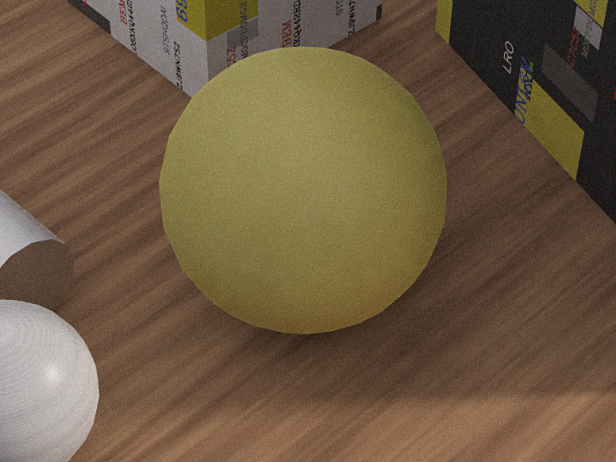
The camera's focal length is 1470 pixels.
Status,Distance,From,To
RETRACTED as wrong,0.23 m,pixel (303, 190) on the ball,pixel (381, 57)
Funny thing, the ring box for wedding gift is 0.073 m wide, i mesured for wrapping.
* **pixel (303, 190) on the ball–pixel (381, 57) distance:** 0.13 m.
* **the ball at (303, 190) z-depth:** 0.31 m.
